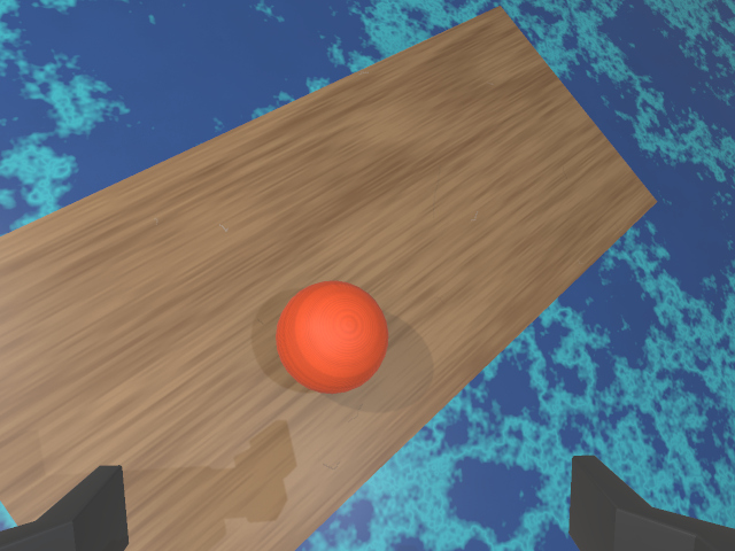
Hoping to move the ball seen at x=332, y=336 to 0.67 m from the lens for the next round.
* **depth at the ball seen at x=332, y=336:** 0.226 m
